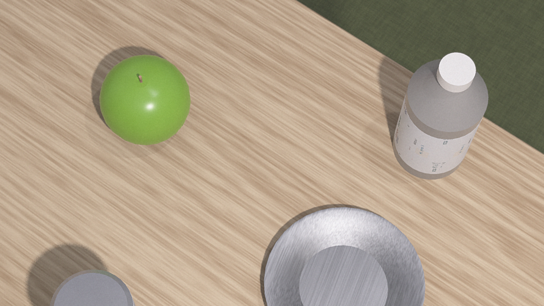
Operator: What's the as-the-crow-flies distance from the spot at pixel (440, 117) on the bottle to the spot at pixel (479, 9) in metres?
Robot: 1.298
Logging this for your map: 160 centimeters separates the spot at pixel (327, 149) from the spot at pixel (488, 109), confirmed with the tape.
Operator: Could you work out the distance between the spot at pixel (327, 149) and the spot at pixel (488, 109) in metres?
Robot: 1.6
